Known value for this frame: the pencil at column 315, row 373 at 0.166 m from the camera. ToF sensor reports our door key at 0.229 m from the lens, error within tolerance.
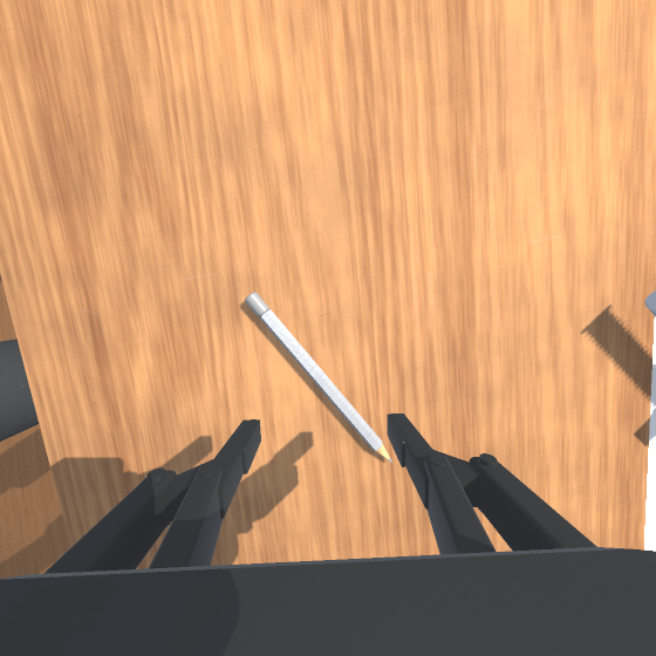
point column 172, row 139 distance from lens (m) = 0.155
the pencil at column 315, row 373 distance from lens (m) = 0.166
